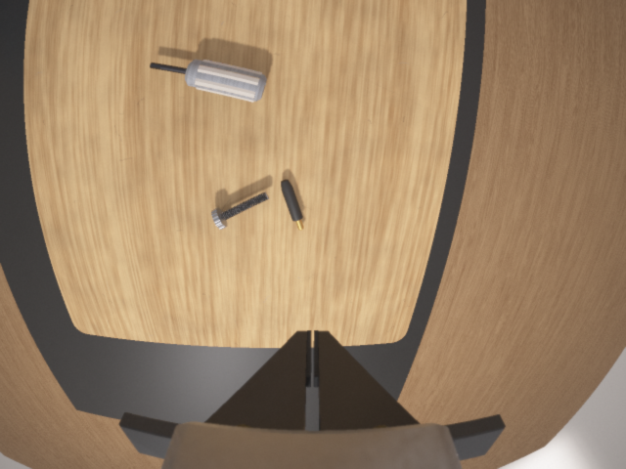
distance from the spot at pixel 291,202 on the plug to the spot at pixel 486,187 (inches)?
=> About 50.4 inches apart.
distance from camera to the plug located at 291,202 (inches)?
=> 10.5 inches.
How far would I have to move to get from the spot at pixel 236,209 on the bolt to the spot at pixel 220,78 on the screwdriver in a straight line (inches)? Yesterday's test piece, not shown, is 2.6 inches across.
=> About 4.3 inches.
